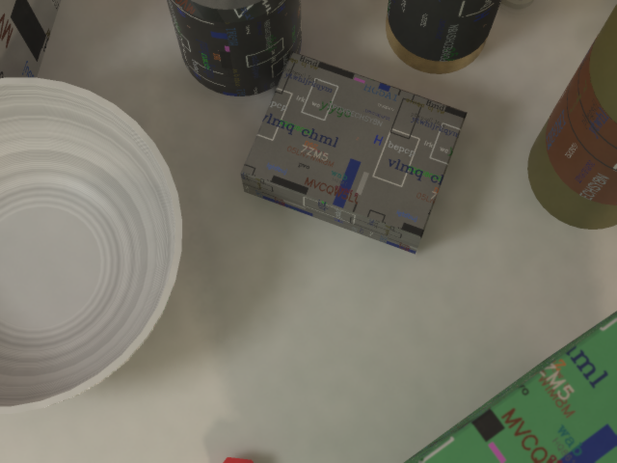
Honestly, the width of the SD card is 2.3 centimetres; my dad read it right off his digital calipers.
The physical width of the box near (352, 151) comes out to 8.8 centimetres.
